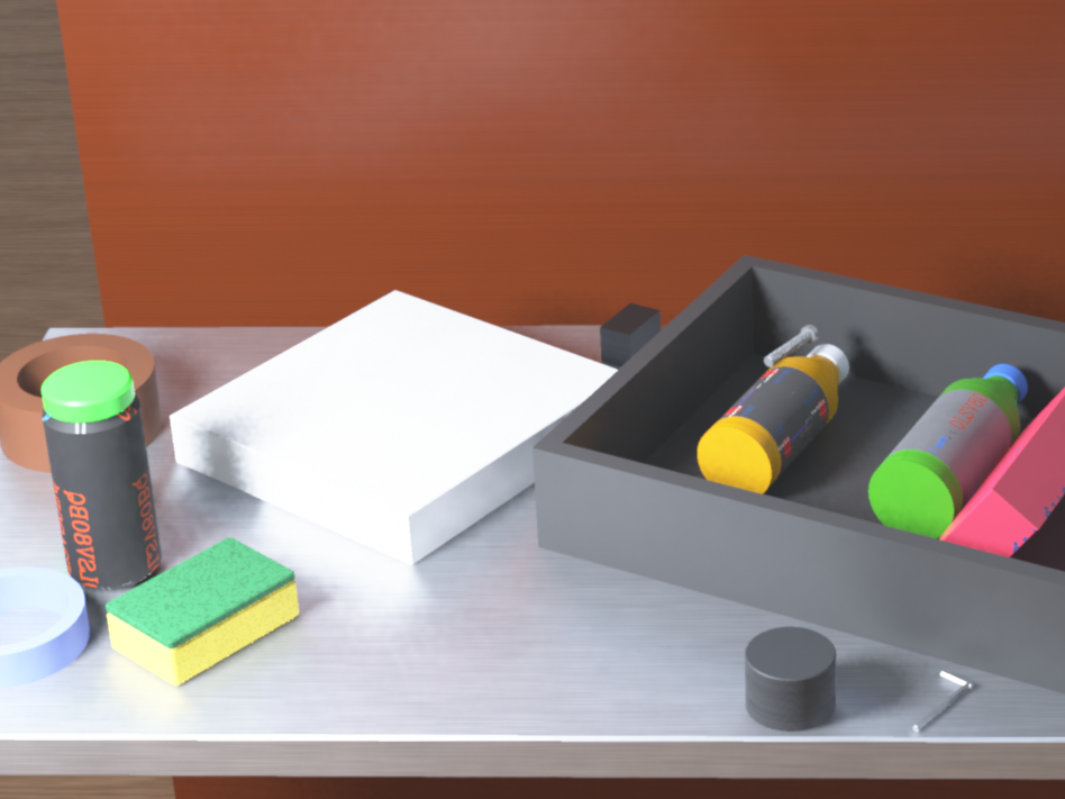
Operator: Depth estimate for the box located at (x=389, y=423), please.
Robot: 1.7 meters
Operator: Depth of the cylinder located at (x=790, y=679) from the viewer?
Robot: 1.43 meters
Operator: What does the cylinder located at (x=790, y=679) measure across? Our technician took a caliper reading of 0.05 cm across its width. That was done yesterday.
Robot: 0.05 cm can't be right. It looks like about 0.05 meters.
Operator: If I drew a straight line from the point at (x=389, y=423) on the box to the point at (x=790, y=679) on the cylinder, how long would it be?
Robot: 0.39 meters
